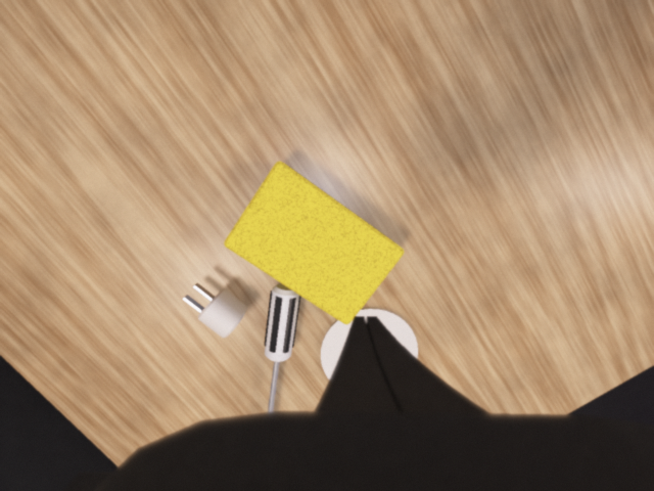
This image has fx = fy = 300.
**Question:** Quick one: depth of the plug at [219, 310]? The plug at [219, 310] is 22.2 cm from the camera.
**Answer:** 22.2 cm

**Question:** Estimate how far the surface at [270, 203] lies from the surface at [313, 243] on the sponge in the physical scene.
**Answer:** 4.2 cm

